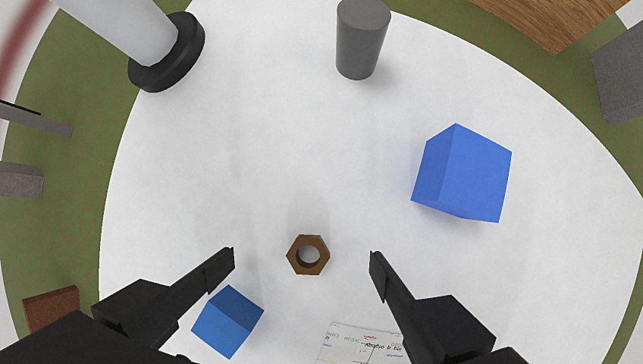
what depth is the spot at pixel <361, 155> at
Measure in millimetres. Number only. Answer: 166
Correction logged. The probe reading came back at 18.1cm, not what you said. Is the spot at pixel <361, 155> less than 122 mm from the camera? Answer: No.
